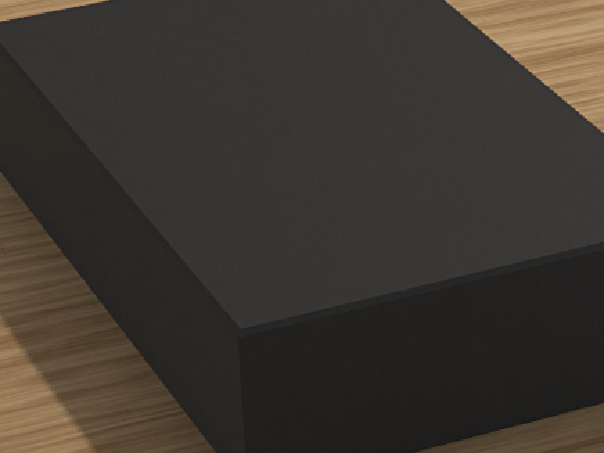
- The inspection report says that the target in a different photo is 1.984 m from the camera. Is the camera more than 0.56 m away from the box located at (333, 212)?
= No
